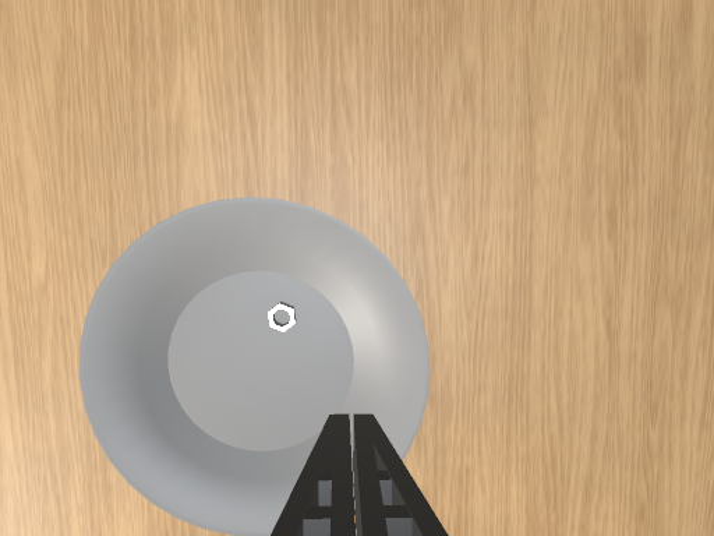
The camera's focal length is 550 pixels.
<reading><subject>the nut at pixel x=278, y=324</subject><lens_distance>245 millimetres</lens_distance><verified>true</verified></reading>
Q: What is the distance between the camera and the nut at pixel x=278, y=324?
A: 245 millimetres
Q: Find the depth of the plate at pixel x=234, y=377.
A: About 252 millimetres
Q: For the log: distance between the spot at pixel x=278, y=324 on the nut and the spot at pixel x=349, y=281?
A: About 38 millimetres
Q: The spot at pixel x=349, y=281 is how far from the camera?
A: About 241 millimetres
